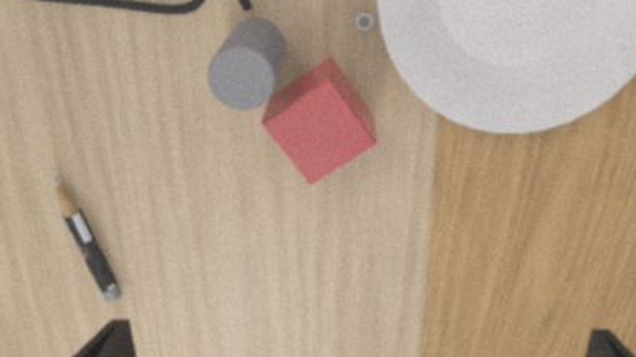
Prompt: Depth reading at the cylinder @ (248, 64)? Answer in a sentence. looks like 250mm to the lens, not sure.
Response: The depth is 328mm.

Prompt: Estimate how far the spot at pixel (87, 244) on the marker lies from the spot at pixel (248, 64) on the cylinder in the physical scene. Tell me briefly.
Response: Somewhere around 195mm.

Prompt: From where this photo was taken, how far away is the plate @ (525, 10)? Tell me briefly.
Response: Looks like 371mm.

